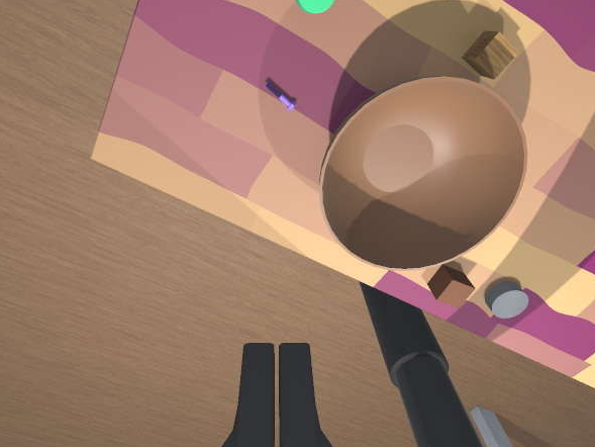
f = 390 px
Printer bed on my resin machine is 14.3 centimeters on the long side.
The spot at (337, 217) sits 42.6 centimeters from the camera.
